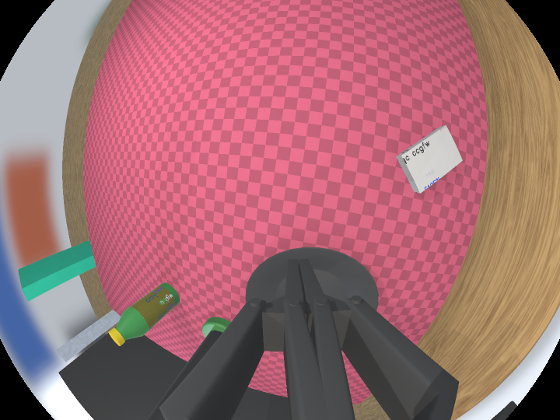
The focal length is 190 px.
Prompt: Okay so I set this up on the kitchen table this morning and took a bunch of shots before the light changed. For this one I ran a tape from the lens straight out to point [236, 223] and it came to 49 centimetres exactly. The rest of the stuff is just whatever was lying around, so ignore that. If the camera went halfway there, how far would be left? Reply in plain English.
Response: Going by the figure you gave, it's 24.5 centimetres.

